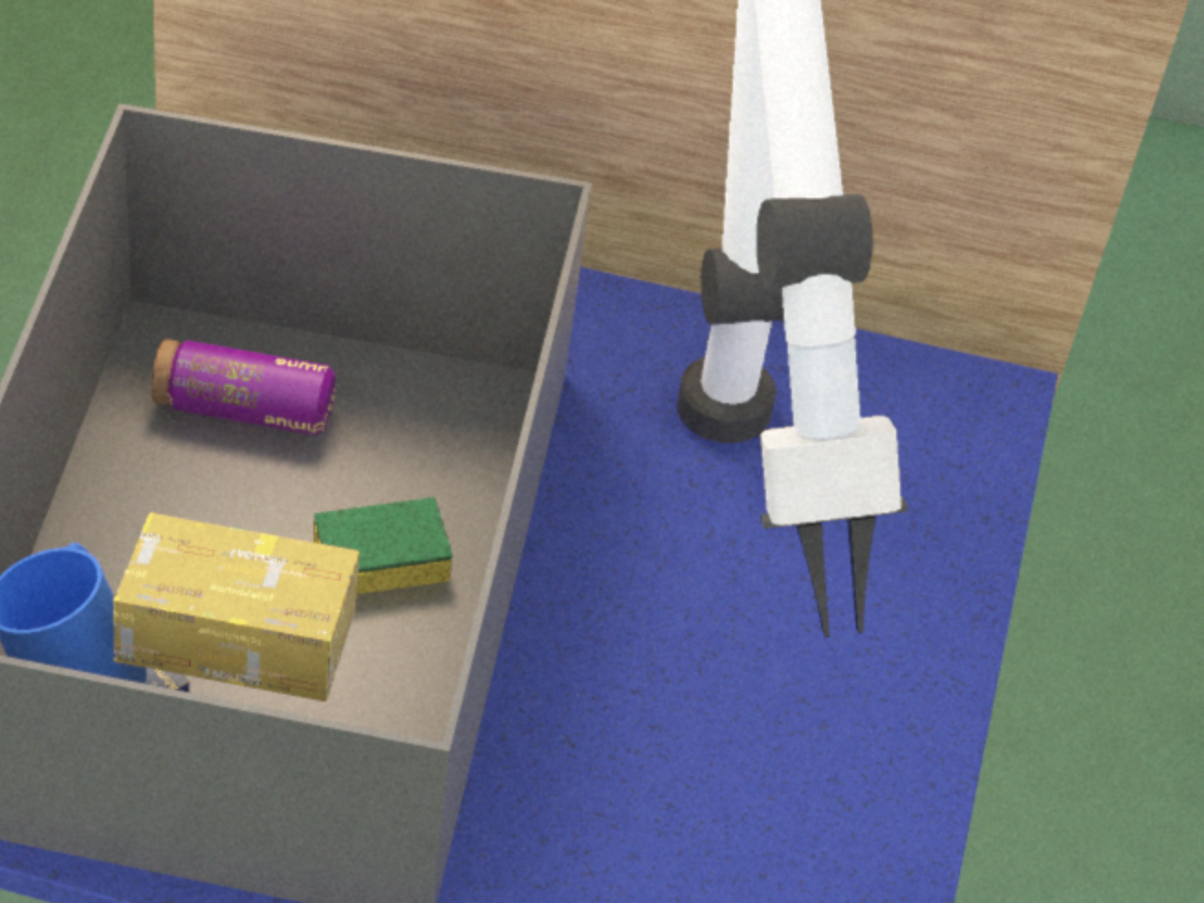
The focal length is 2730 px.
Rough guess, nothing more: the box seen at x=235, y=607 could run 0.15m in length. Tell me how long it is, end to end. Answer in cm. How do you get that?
Distance from the camera ≈ 196.8 cm
Edge pixels: (121, 584), (349, 628)
Size in pixels = sqrt((349 - 121)^2 + (628 - 584)^2) = 232 px
Physical size = distance from the camera * size in pixels / focal length = 196.8 * 232 / 2730 = 16.7 cm
